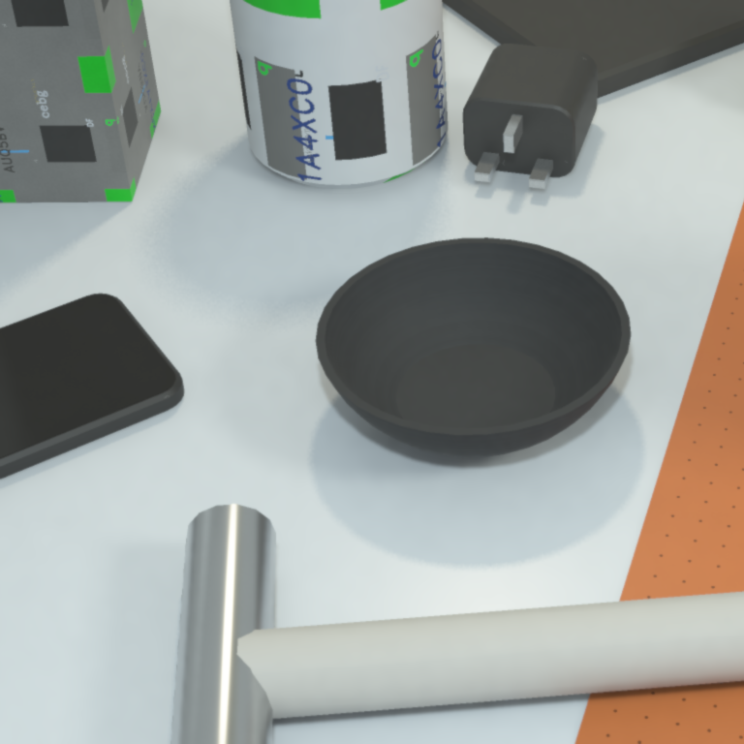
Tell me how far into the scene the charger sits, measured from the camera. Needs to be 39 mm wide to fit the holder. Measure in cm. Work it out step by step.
Actual size ≈ 5.1 cm
Edge pixels: (464, 108), (590, 123)
Size in the image = √((590 - 464)² + (123 - 108)²) = 127 px
Focal length ≈ 1730 px
Distance from the camera = focal length × actual size / size in the image = 1730 × 5.1 / 127 = 69.5 cm
